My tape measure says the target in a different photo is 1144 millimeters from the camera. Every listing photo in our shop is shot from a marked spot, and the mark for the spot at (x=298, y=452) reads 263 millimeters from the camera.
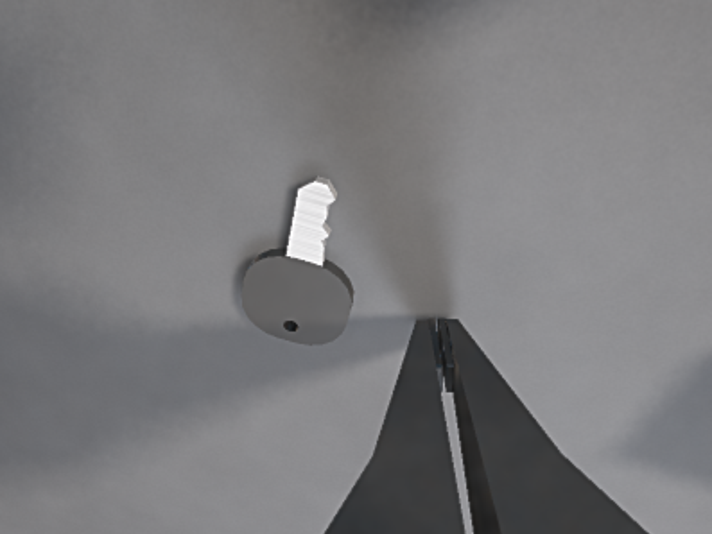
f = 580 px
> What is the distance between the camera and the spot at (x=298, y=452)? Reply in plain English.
Measured from the camera, the spot at (x=298, y=452) is 263 millimeters away.
